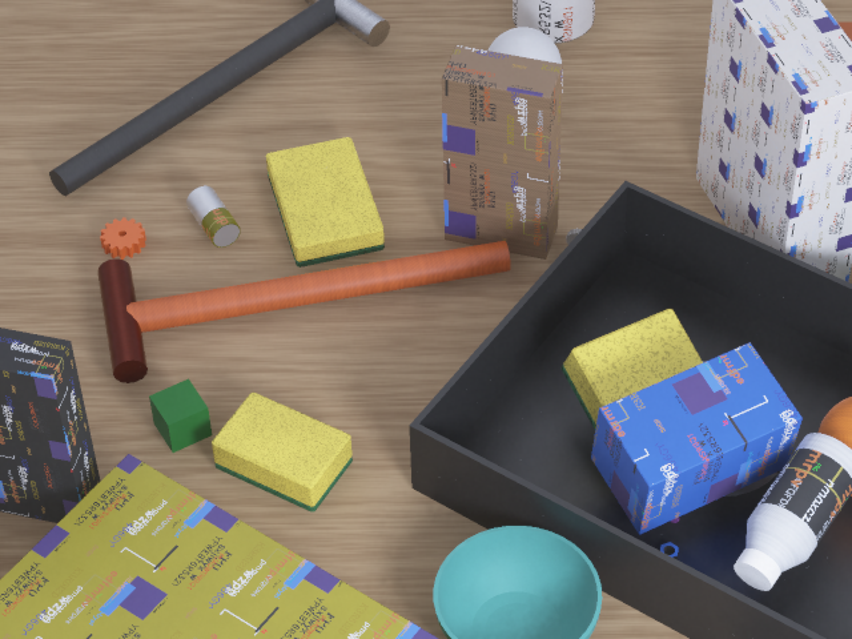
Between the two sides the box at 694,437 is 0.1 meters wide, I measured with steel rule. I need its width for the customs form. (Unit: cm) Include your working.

True size = 10.0 cm (given)
No estimate is needed, so the answer is 10.0 cm.
